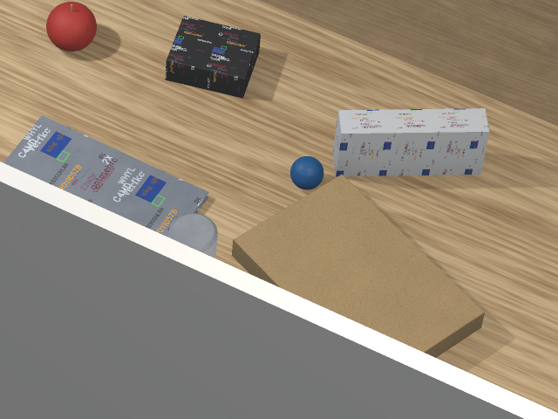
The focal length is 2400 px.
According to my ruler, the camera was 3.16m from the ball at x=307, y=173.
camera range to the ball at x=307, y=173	3.16m
